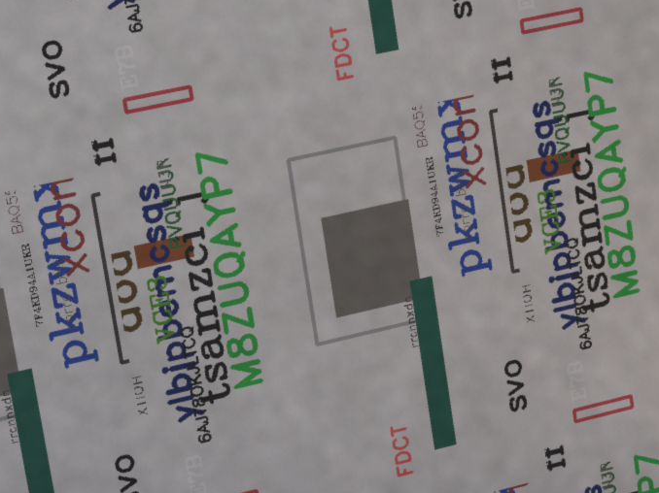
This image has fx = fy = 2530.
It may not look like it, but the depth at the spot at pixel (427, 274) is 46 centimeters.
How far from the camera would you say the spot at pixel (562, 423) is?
47.4 centimeters.
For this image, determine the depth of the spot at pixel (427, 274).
46 centimeters.
